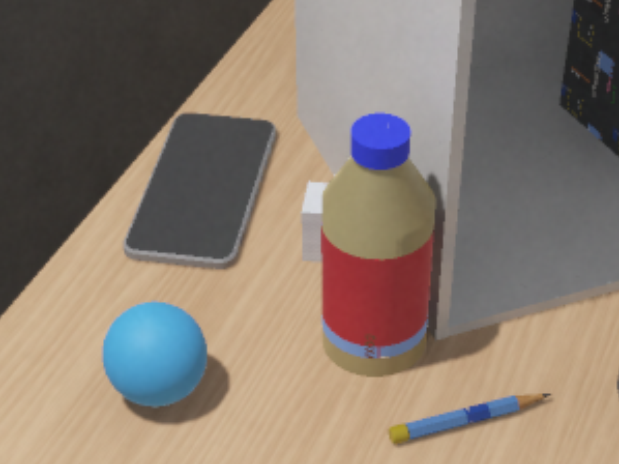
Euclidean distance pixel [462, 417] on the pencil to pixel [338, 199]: 136 mm
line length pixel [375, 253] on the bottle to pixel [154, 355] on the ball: 127 mm
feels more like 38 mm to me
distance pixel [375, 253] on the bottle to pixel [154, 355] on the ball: 127 mm
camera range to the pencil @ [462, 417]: 741 mm
